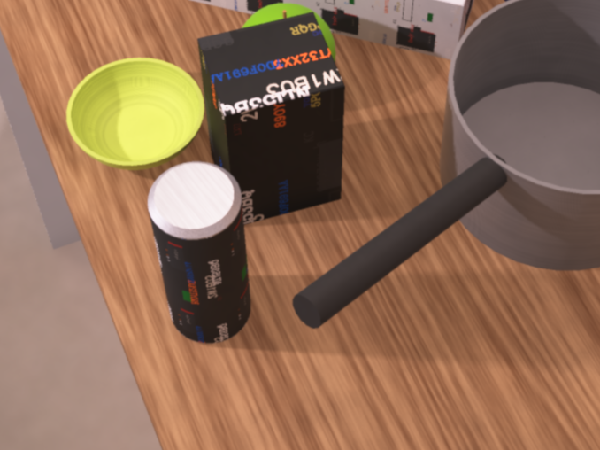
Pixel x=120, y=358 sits 178.3 centimeters from the camera.
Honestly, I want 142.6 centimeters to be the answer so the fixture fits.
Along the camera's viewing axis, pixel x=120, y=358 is 178.3 centimeters out.
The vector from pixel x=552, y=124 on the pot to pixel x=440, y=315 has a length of 18.1 centimeters.
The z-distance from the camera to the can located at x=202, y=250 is 68.1 centimeters.
